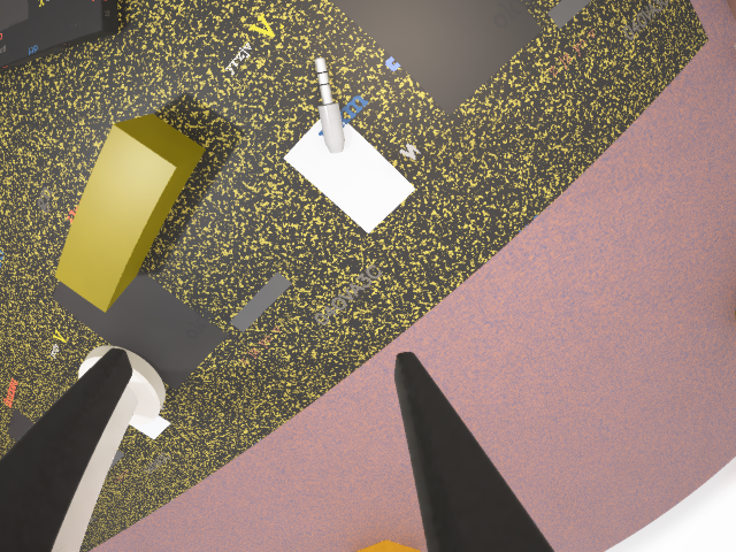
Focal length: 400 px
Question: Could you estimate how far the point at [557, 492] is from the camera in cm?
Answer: roughly 191.7 cm

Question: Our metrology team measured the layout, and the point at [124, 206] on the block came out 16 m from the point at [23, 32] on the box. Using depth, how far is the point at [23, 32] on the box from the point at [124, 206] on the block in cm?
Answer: I think there's been a mix-up: it looks like 15.9 cm, not 16 m.

